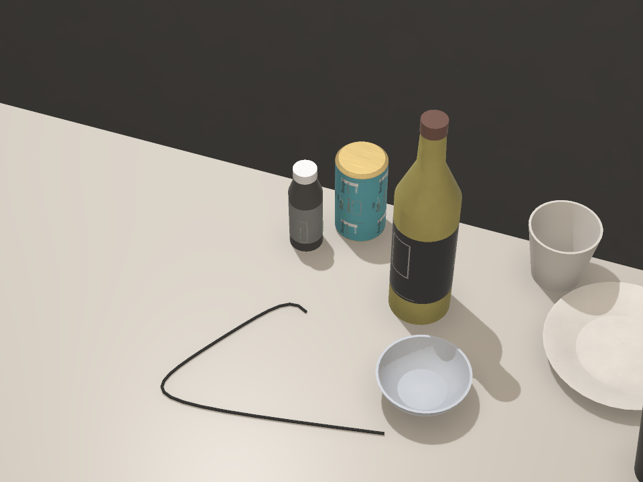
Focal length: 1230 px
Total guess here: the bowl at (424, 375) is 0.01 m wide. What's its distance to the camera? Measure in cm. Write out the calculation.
True span ≈ 11.0 cm
Endpoints: (376, 375), (472, 375)
Span in pixels = 472 - 376 = 96 px
Distance = focal length · true span / span in pixels = 1230 · 11.0 / 96 = 140.9 cm
